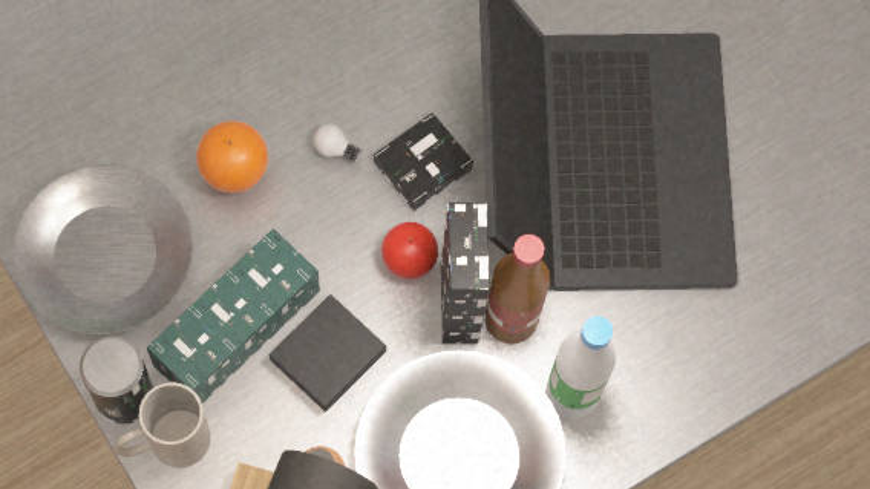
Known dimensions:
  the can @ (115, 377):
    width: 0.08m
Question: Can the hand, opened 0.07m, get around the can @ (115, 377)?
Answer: no

